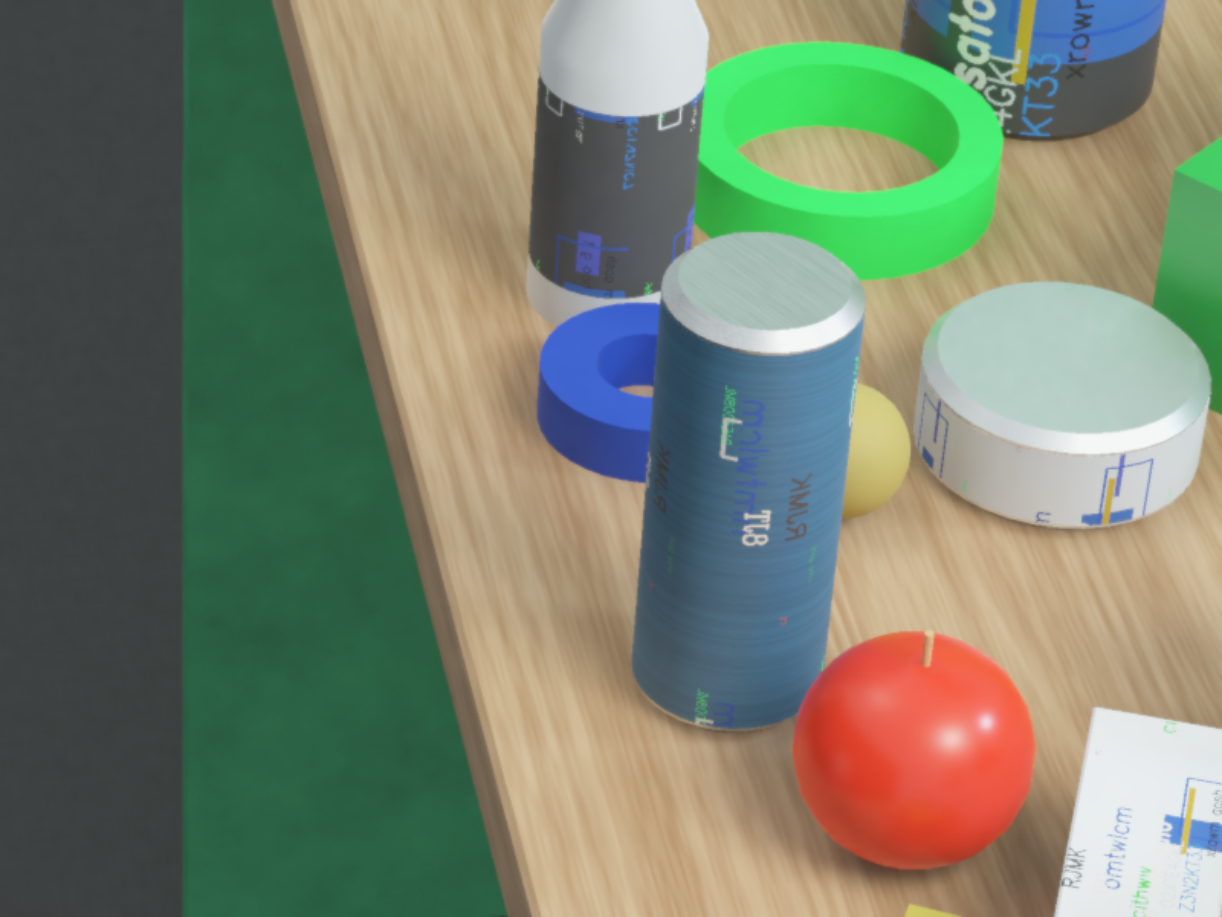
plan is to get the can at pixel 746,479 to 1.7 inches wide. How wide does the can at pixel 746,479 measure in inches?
Somewhere near 2 inches.
